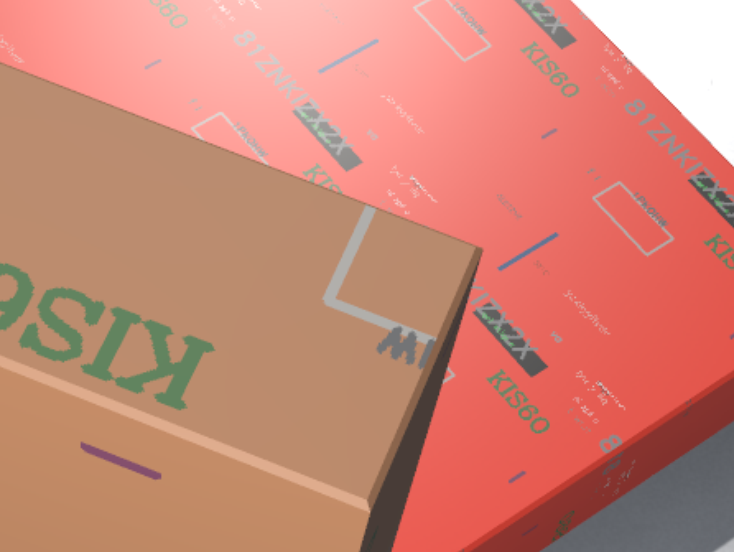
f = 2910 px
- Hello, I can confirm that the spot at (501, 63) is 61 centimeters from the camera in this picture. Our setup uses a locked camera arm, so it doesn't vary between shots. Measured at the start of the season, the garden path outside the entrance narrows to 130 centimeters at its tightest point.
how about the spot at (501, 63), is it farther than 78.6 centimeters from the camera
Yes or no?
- No
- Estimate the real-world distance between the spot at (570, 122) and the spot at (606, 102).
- Approximately 1 centimeter
